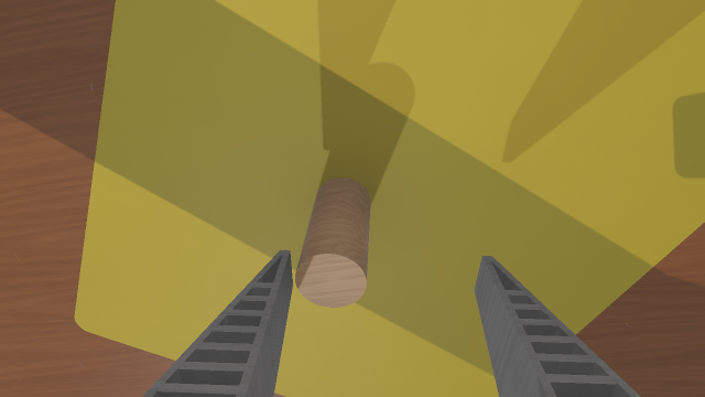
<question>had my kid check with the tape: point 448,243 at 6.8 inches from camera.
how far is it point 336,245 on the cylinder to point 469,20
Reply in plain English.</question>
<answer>Straight line: 3.1 inches.</answer>
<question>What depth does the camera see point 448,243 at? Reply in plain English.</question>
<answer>Based on your figure, 6.8 inches.</answer>
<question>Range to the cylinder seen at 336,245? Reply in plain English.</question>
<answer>Depth: 4.9 inches.</answer>
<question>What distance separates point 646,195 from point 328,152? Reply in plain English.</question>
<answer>4.7 inches</answer>
